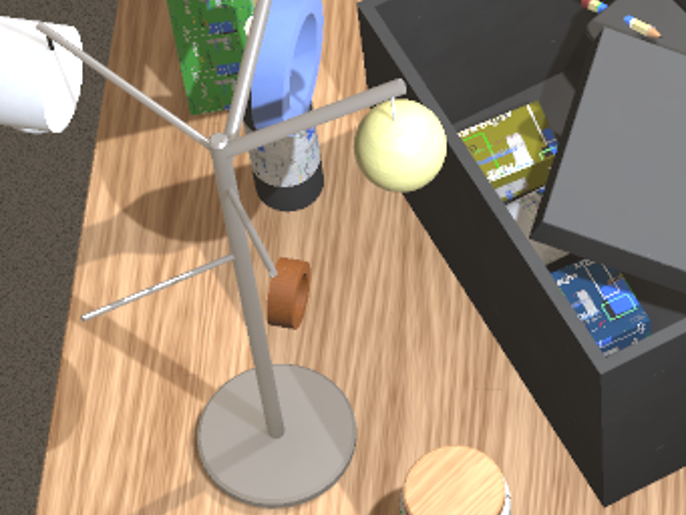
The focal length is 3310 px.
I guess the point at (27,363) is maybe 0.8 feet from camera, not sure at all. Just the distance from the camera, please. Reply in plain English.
Roughly 11.5 feet.

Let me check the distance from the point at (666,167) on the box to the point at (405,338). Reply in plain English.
Roughly 1 foot.

